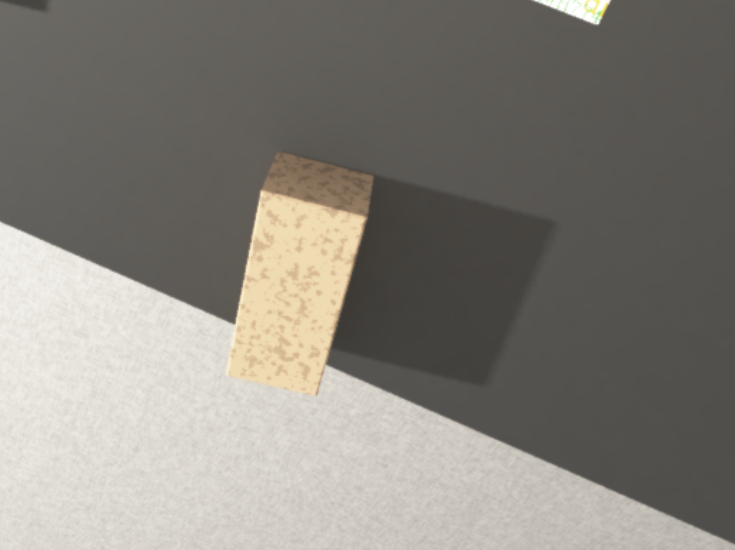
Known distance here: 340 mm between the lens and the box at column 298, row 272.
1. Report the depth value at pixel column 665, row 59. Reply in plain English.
The camera is 322 mm from pixel column 665, row 59.
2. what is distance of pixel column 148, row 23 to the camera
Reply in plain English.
331 mm from the camera.
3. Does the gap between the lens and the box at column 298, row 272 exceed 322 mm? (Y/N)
Y.
